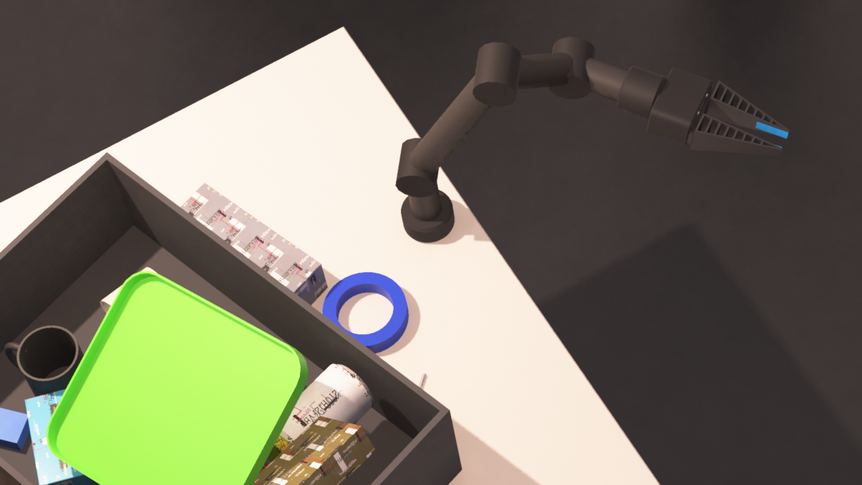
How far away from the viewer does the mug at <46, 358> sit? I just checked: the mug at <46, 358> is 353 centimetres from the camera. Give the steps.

Depth ≈ 353.0 cm (as stated)
No estimate is needed, so the answer is 353.0 cm.
